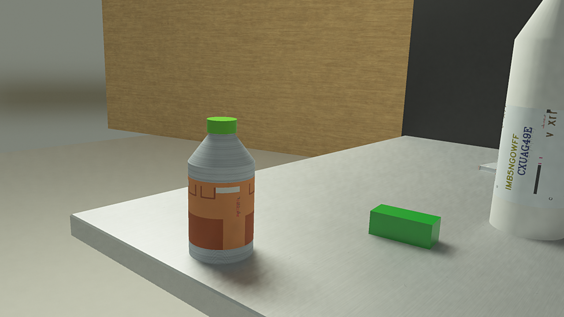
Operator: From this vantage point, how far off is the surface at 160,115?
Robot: 545.1 centimetres.
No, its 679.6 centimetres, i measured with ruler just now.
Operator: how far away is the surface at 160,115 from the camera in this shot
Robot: 679.6 centimetres.
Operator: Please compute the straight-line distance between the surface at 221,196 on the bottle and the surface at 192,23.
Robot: 609.8 centimetres.
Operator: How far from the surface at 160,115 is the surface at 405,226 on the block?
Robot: 650.1 centimetres.
